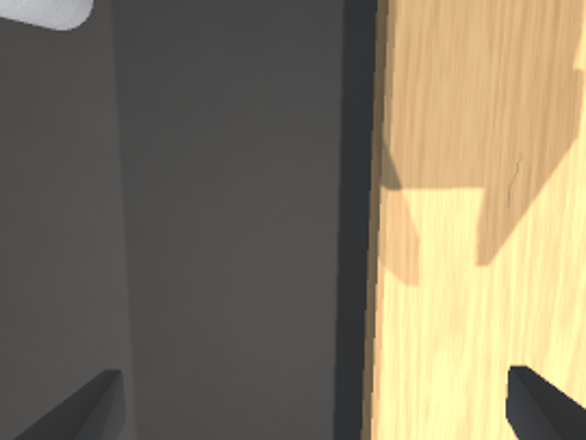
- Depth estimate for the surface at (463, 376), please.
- 18.3 cm
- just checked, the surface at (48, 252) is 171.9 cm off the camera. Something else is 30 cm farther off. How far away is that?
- 201.9 cm
